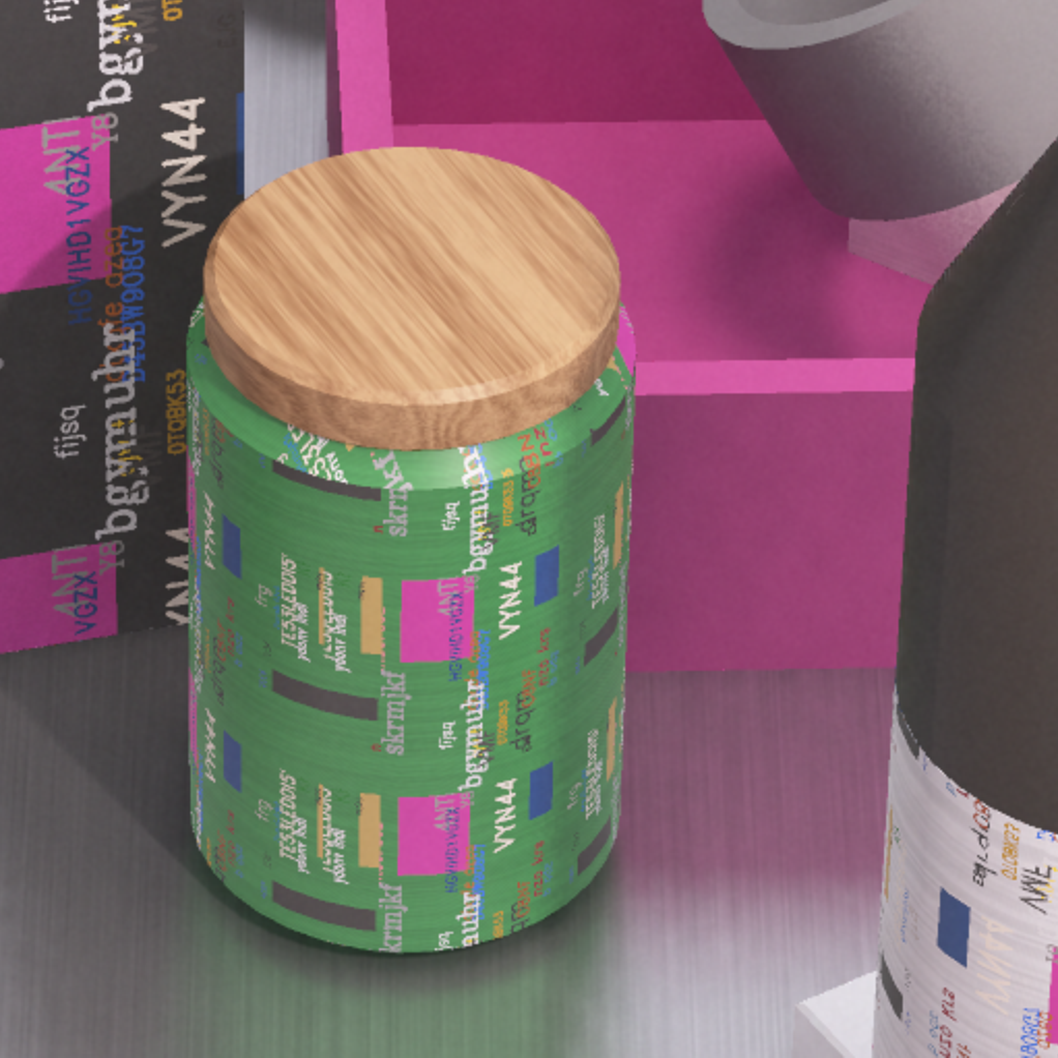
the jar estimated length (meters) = 0.16
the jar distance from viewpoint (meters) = 1.54
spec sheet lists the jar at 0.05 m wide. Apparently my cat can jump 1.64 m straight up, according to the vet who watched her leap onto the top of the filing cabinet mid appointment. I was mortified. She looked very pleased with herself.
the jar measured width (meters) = 0.05
